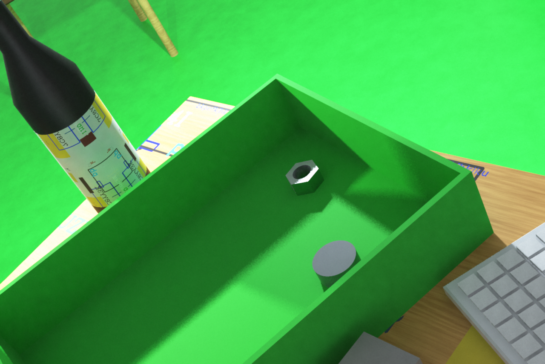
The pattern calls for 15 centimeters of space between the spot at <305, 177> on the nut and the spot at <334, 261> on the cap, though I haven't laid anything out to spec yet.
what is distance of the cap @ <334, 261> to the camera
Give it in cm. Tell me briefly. It's about 74 centimeters away.
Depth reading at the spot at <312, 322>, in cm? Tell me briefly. About 63.8 centimeters.
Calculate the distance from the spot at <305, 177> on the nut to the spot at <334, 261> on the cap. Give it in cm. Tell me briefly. About 13 centimeters, straight-line.
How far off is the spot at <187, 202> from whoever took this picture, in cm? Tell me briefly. It's 89.6 centimeters away.
